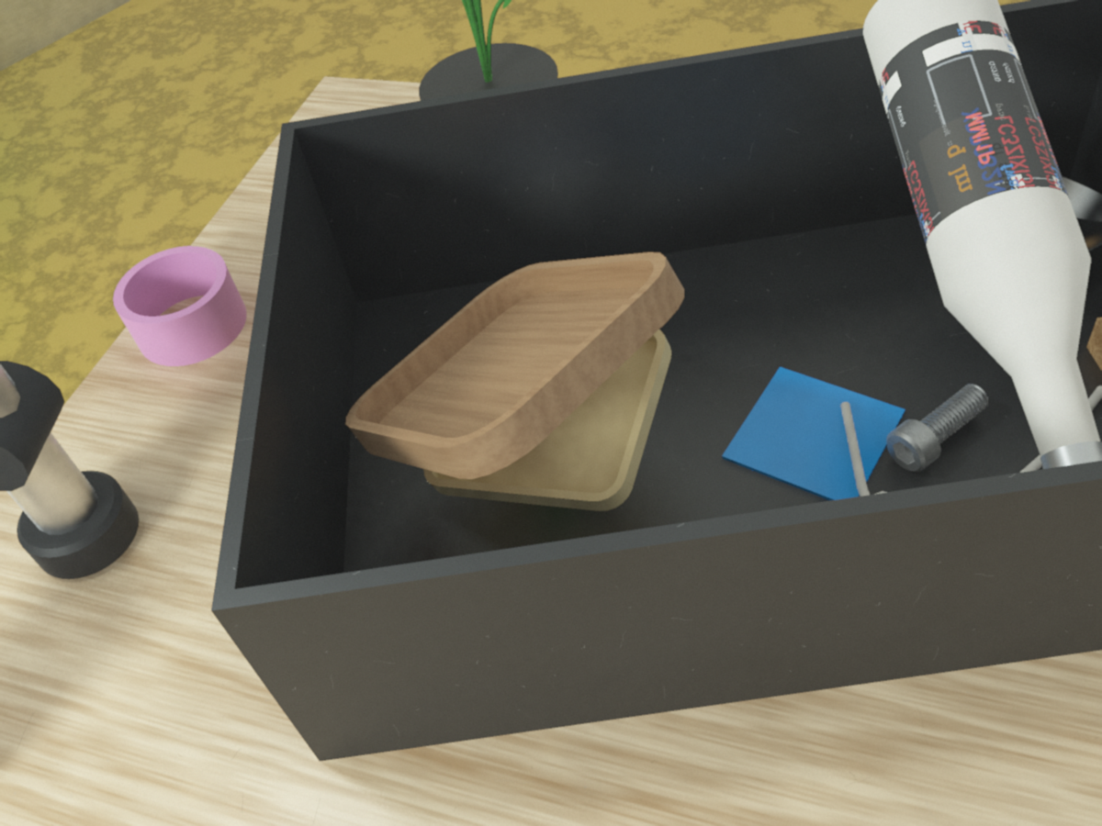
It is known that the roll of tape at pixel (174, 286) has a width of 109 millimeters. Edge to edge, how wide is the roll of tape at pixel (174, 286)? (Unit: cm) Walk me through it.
Physical size ≈ 10.9 cm, as given
No estimate is needed, so the answer is 10.9 cm.
